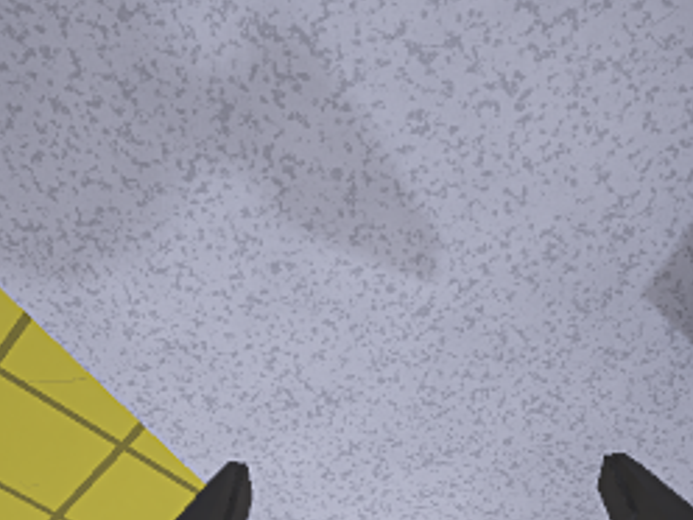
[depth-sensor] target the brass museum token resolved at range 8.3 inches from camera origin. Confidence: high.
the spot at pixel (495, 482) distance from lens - 7.9 inches
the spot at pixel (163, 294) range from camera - 7.1 inches
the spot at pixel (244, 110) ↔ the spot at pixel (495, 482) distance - 5.5 inches
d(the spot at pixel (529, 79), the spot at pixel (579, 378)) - 3.4 inches
